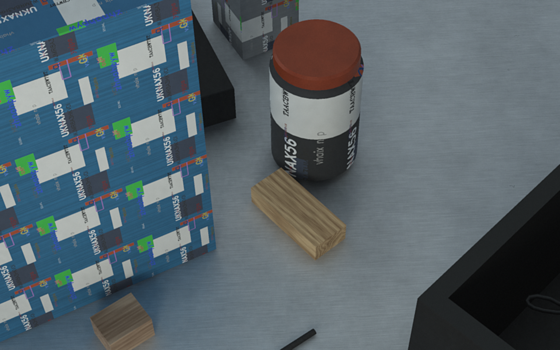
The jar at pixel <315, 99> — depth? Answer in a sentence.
The camera is 30.8 inches from the jar at pixel <315, 99>.

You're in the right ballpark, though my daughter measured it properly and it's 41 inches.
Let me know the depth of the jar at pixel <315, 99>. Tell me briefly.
41 inches from the camera.

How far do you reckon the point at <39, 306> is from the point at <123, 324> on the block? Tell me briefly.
Straight line: 3.6 inches.

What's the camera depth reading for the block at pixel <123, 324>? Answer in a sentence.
That's 39.4 inches.

